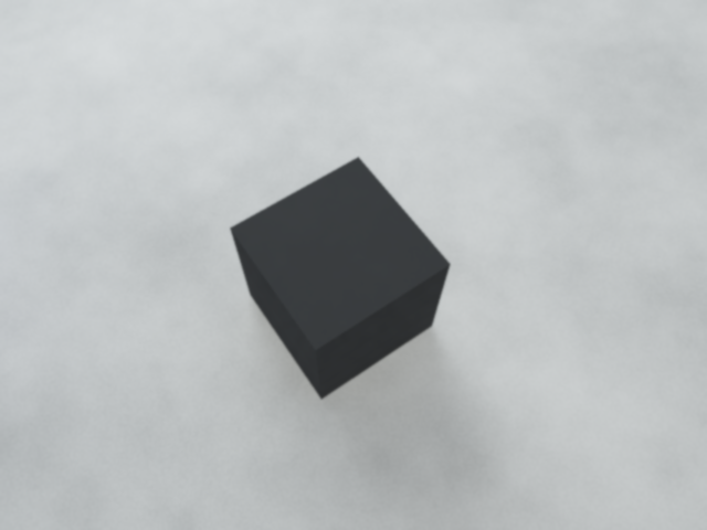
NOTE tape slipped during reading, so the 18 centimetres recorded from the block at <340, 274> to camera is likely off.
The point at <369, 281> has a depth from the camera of 19.2 centimetres.
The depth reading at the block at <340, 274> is 19.3 centimetres.
